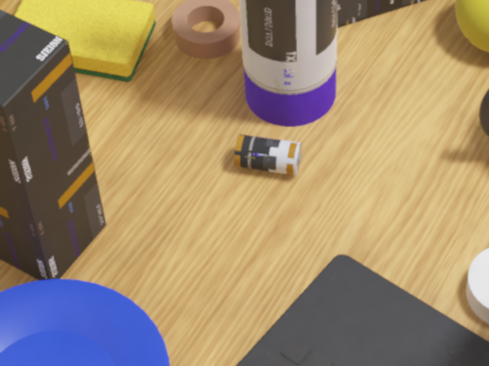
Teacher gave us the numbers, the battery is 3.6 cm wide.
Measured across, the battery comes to 3.6 cm.
